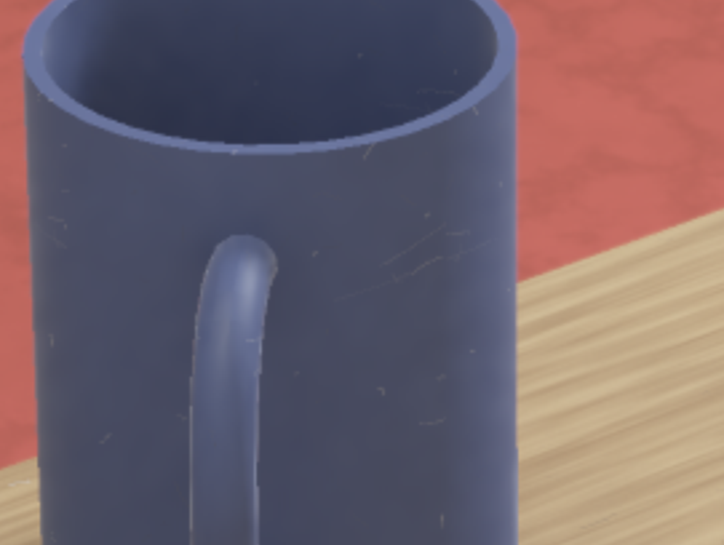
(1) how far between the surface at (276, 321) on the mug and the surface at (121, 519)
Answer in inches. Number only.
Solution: 1.8
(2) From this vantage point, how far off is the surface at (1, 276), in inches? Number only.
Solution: 112.6
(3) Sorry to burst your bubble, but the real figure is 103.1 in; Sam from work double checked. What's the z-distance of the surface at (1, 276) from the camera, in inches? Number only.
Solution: 103.1
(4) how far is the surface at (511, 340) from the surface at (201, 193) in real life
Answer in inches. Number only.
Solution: 2.4
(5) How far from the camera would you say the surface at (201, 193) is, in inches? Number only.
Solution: 36.3
